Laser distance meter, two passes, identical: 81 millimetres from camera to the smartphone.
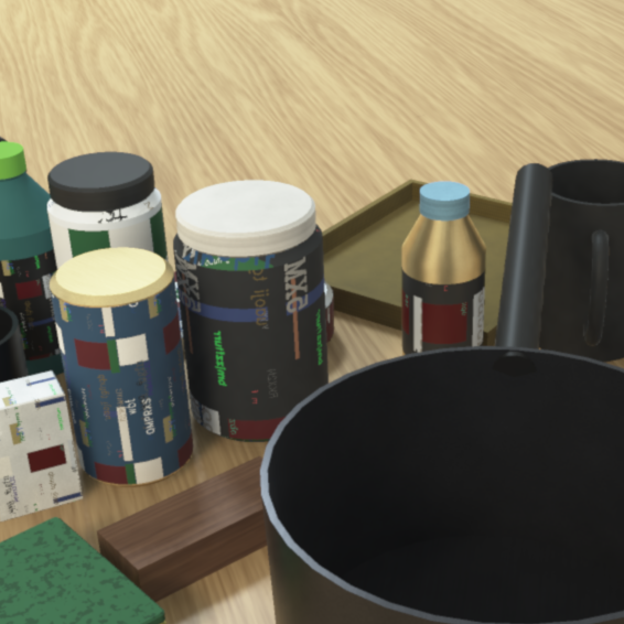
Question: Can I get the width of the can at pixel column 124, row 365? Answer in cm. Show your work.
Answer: Depth ~ 67.3 cm
Edges: (65, 375), (183, 359)
Size in pixels = sqrt((183 - 65)**2 + (375 - 359)**2) = 119 px
Focal length ~ 1240 px
True size = depth * size in pixels / focal length = 67.3 * 119 / 1240 = 6.5 cm
